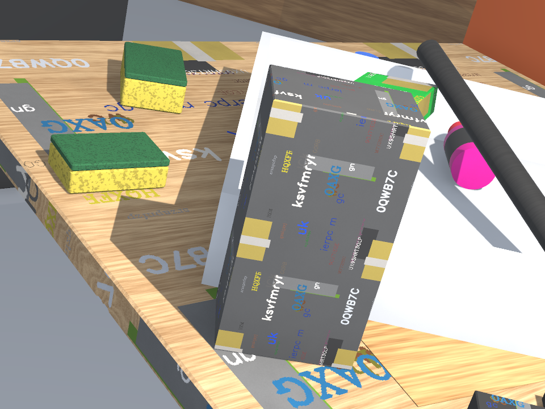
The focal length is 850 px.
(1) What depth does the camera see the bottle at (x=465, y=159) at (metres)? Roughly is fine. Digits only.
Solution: 0.85
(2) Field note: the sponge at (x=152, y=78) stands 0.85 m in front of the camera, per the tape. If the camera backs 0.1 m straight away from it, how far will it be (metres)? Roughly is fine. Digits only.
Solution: 0.95
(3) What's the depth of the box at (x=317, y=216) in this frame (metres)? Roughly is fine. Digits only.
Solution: 0.51
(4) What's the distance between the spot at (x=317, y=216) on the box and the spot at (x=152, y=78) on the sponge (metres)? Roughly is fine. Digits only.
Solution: 0.4
